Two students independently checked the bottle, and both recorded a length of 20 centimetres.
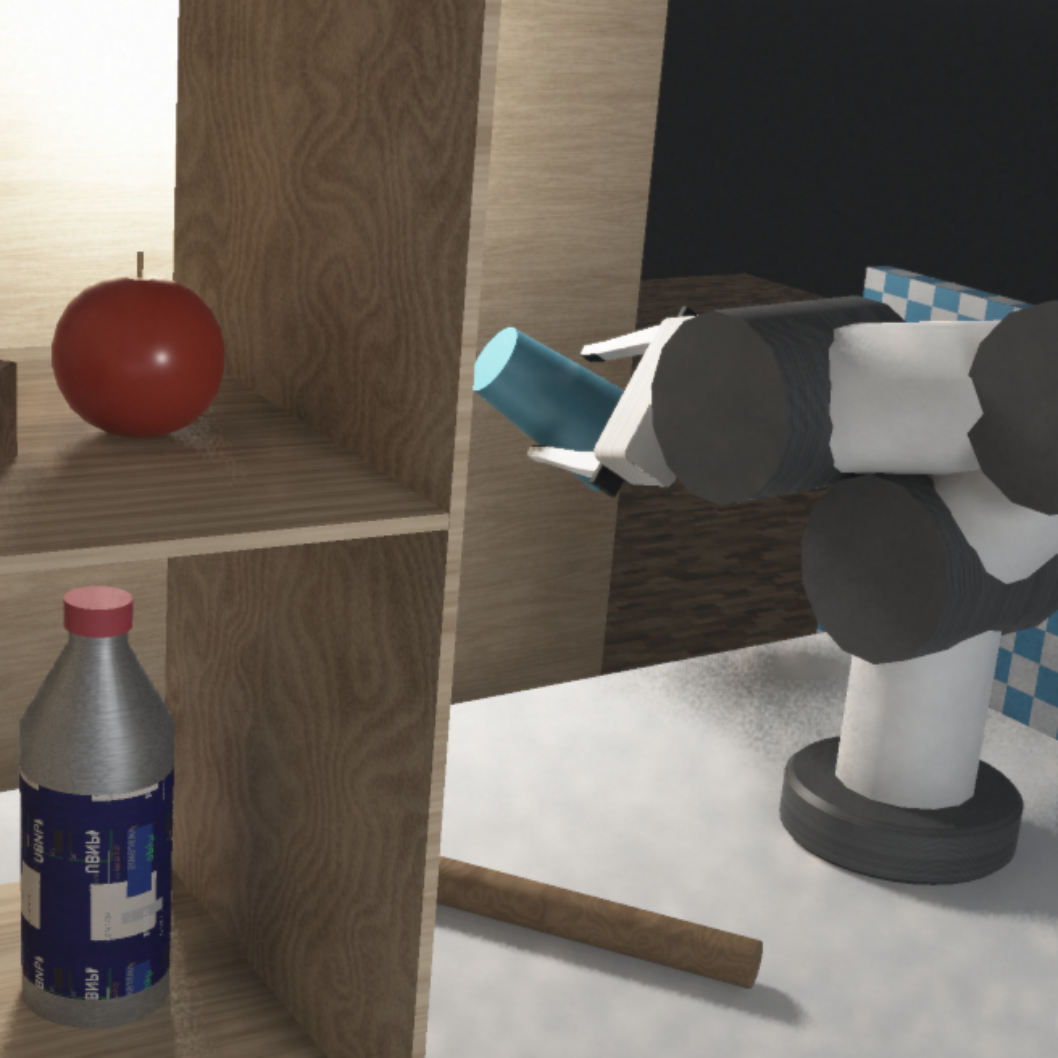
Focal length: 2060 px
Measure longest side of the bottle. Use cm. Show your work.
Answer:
Physical span = 20.0 cm (as stated)
No estimate is needed, so the answer is 20.0 cm.
